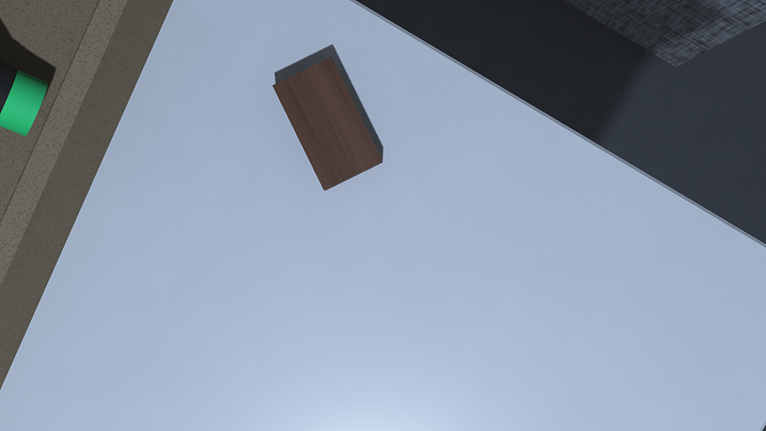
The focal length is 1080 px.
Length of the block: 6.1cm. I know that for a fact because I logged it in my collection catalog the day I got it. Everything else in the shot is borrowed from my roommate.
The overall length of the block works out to 6.1cm.
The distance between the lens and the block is 56.3cm.
